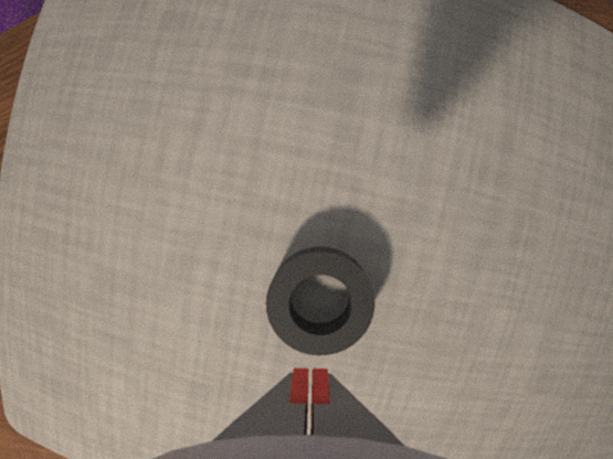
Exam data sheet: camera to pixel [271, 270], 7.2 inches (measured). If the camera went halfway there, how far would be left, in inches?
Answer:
3.6 inches.
